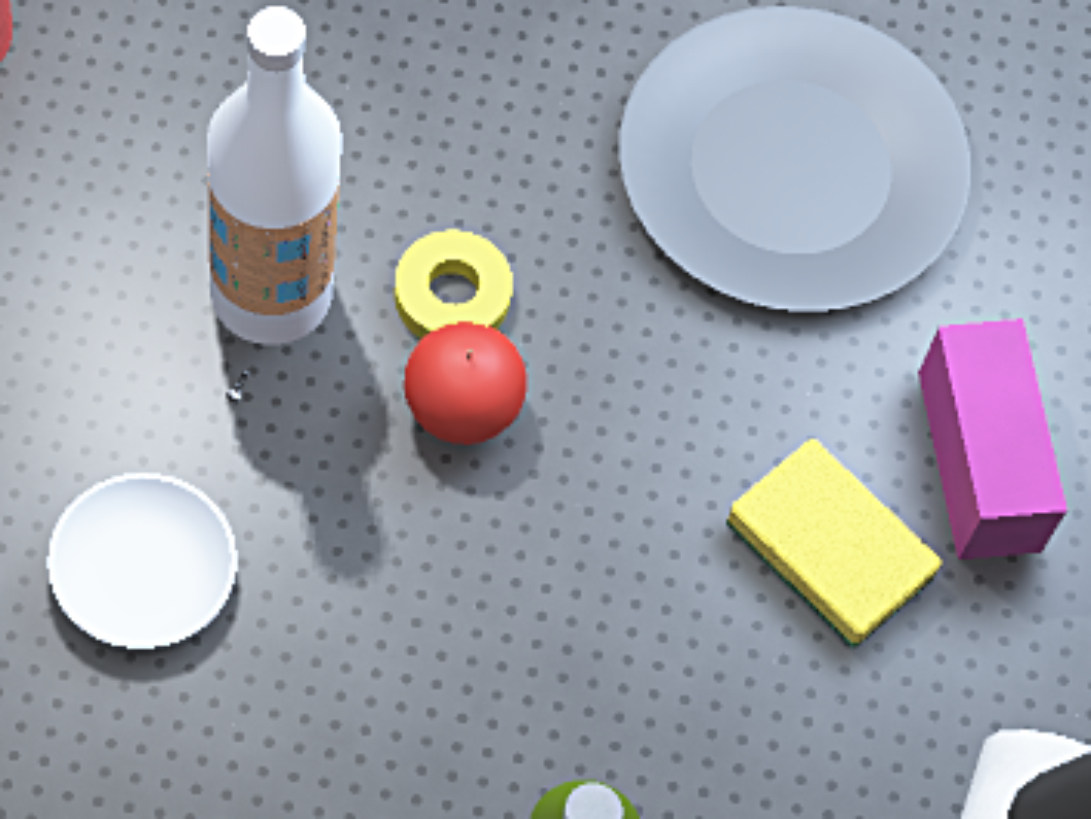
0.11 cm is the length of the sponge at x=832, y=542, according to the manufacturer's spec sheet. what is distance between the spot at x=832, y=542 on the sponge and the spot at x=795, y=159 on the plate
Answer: 0.27m
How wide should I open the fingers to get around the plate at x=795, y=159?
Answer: 0.22m
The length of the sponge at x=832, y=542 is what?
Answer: That 0.11 cm doesn't fit this picture. I'd estimate 0.11m.
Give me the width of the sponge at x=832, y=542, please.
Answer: 0.08m
